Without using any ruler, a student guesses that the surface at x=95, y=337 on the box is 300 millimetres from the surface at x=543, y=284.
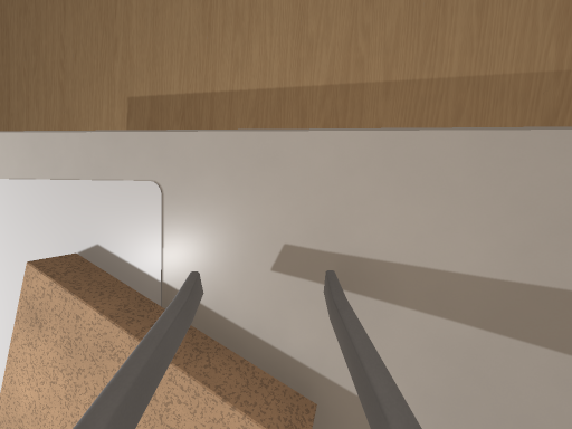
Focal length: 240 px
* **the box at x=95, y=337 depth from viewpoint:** 165 millimetres
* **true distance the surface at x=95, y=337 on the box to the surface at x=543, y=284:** 270 millimetres
